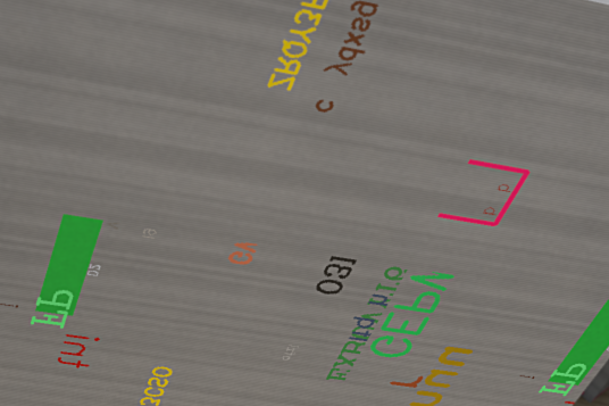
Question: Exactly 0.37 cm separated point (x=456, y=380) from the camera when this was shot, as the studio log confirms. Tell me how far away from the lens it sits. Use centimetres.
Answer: It looks closer to 17.5 cm, so I'd double-check that 0.37 cm.

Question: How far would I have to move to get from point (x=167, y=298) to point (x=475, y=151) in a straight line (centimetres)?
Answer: 4.1 cm

